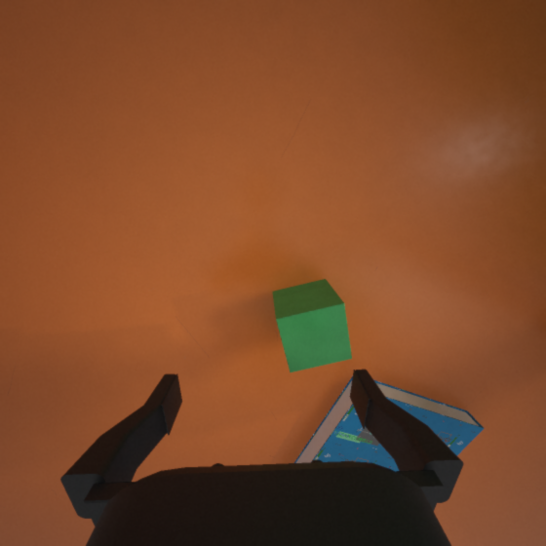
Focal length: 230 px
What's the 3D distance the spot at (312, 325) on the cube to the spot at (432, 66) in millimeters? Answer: It comes to 198 millimetres.
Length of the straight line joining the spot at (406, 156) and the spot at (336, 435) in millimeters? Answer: They're about 274 millimetres apart.
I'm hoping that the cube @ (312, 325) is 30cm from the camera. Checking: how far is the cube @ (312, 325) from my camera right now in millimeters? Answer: Roughly 162 millimetres from the viewpoint.
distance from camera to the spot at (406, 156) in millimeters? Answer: Roughly 174 millimetres.
